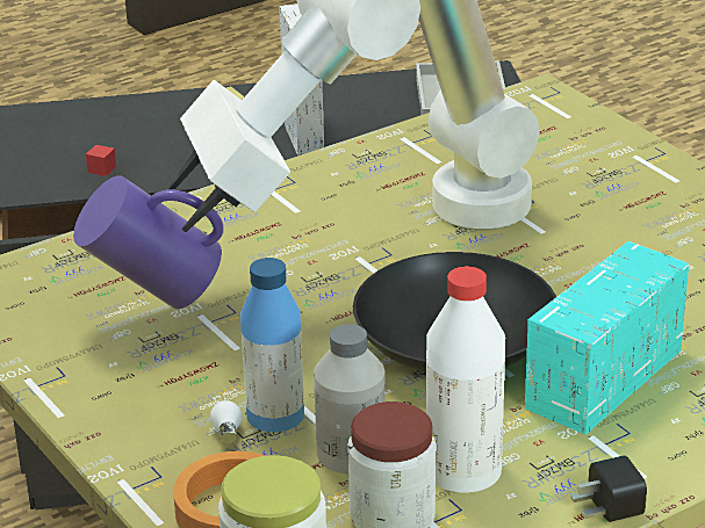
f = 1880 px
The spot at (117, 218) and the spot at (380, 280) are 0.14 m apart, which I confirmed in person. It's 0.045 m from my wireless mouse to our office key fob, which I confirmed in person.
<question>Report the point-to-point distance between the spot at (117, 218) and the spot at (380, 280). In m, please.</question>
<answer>0.14 m.</answer>
